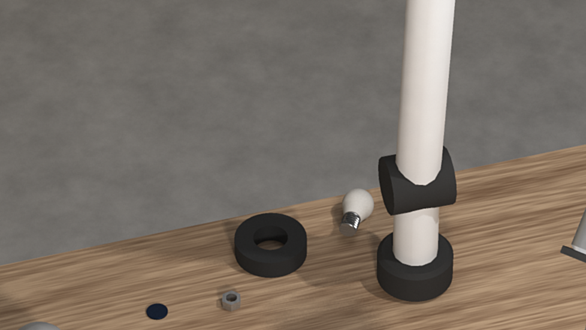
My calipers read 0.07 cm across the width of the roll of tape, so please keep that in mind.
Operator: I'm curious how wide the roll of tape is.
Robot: That 0.07 cm doesn't fit this picture. I'd estimate 0.07 m.
